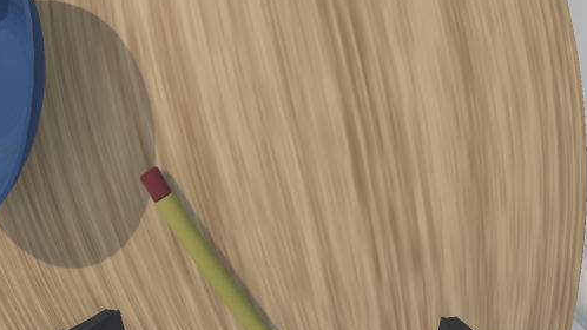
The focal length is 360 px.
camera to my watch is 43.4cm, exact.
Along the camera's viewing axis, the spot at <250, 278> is 17.4cm out.
